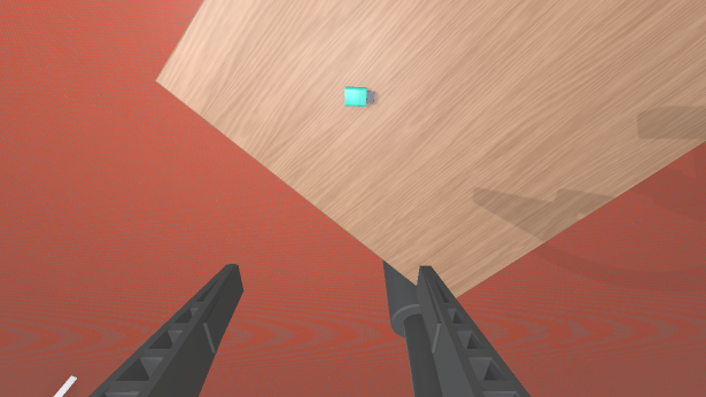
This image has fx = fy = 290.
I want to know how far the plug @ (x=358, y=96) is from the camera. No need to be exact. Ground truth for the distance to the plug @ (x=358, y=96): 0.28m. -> The depth is 0.28m.
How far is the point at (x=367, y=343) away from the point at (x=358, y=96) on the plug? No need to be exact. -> I get 1.73m.
